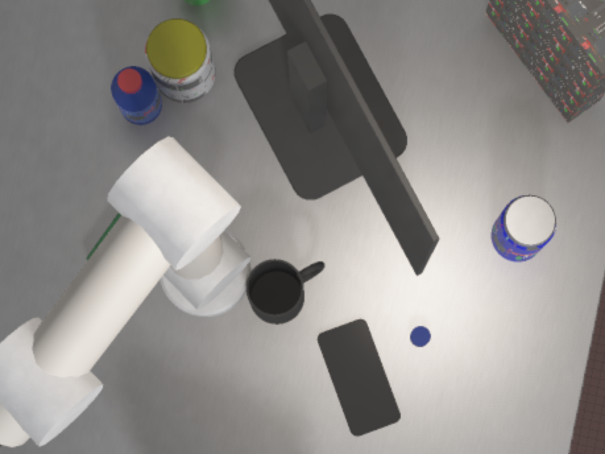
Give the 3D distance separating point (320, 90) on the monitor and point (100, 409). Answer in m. 0.54 m
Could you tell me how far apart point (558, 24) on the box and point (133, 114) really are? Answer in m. 0.57 m
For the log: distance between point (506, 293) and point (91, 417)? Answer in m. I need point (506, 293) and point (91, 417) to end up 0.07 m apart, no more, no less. 0.58 m
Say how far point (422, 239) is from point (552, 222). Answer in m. 0.28 m
